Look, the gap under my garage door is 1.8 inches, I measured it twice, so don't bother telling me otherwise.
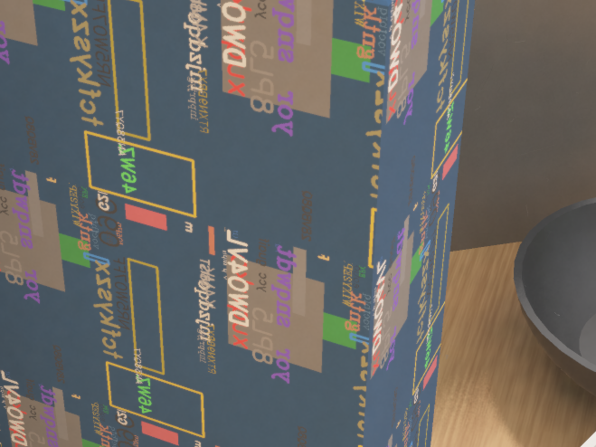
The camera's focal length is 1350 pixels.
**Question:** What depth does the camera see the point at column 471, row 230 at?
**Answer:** 21.8 inches

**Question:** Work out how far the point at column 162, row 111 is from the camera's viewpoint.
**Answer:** 11.9 inches

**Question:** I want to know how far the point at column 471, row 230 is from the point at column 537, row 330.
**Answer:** 3.7 inches

